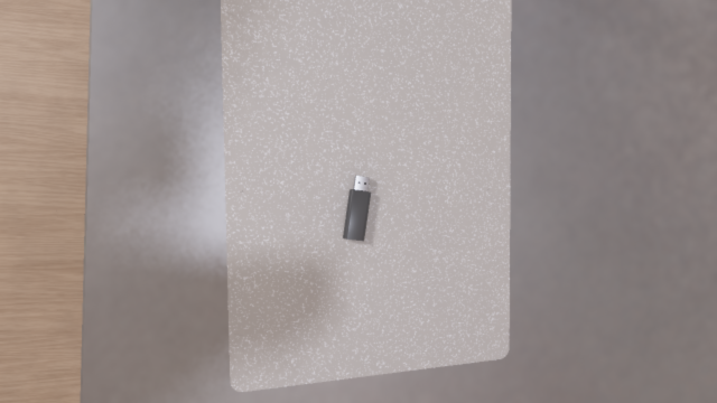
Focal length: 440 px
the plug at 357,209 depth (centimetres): 36.5
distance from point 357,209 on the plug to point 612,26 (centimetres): 31.4
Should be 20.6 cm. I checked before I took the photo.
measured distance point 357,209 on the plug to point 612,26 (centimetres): 20.6
